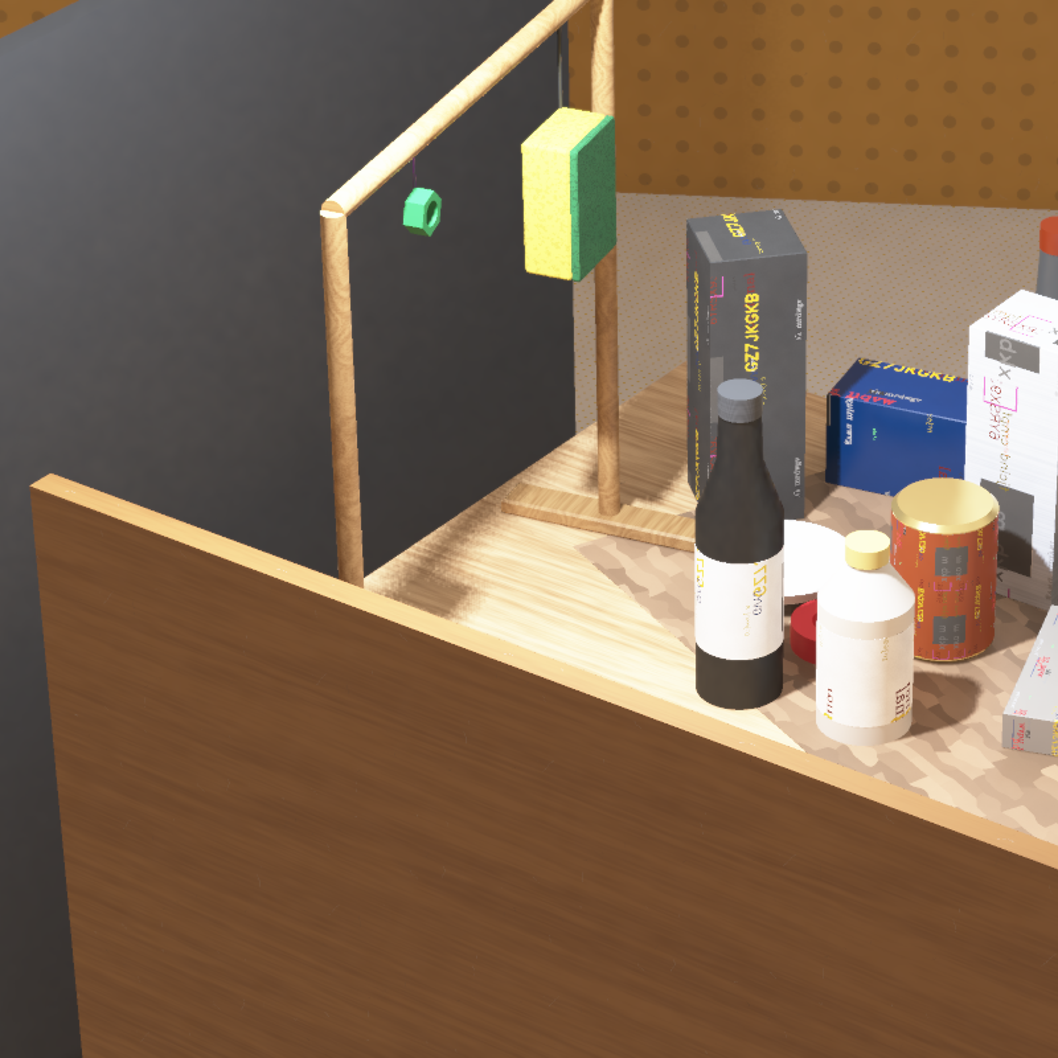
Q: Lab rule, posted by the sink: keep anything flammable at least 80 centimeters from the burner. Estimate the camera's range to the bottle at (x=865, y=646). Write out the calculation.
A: Actual span ≈ 14.8 cm
Endpoints: (862, 745), (868, 531)
Span in the image = √((868 − 862)² + (745 − 531)²) = 214 px
Focal length ≈ 4280 px
Distance from the camera = focal length × actual span / span in the image = 4280 × 14.8 / 214 = 296.0 cm
